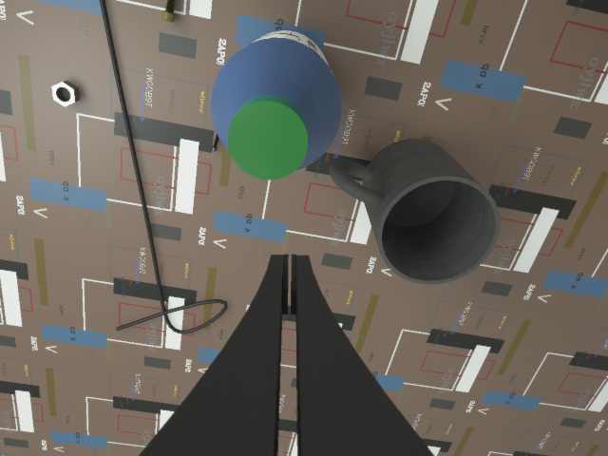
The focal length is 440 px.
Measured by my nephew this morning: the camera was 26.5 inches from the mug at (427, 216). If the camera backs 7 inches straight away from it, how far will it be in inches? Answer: Going by the figure you gave, it's 33.5 inches.
